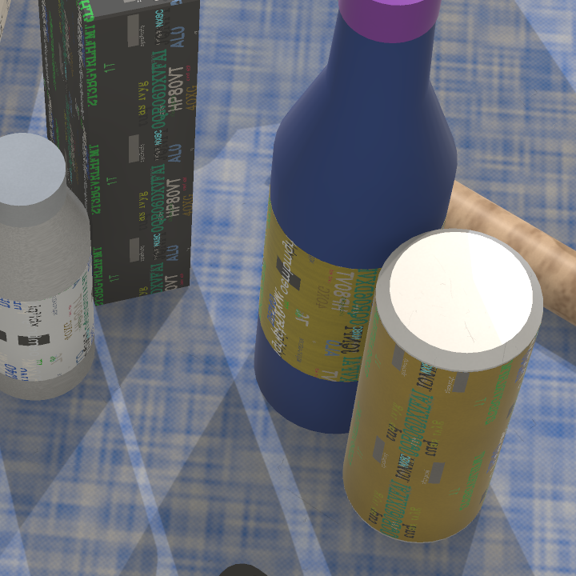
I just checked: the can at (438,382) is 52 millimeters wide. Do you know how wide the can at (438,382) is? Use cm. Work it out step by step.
Physical size ≈ 5.2 cm (your figure)
No estimate is needed, so the answer is 5.2 cm.
